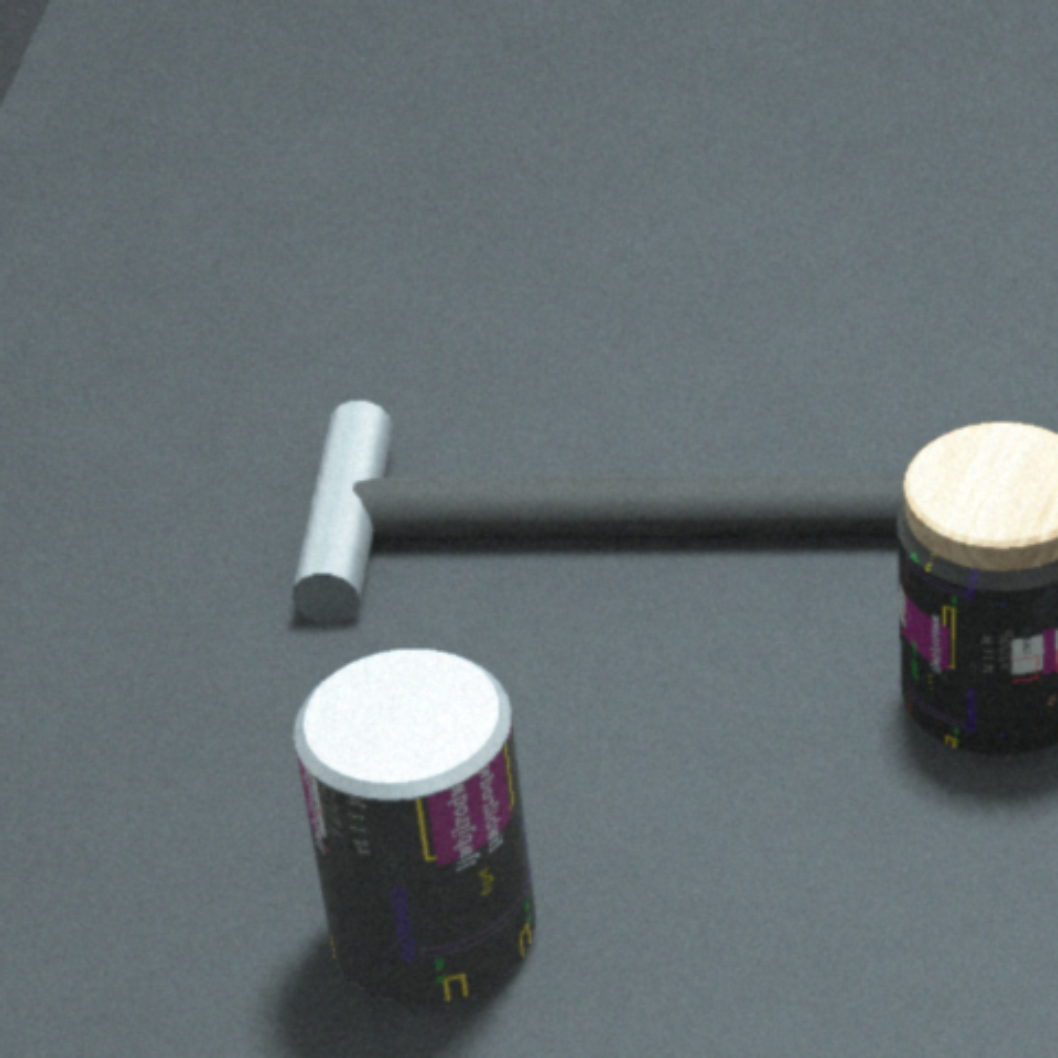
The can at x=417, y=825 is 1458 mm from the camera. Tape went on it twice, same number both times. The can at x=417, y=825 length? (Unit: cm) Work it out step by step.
Distance = 145.8 cm (from the question)
Endpoints: (389, 654), (451, 999)
Span in the image = sqrt((451 - 389)^2 + (999 - 654)^2) = 351 px
Focal length ≈ 3470 px
Physical span = distance * span in the image / focal length = 145.8 * 351 / 3470 = 14.7 cm
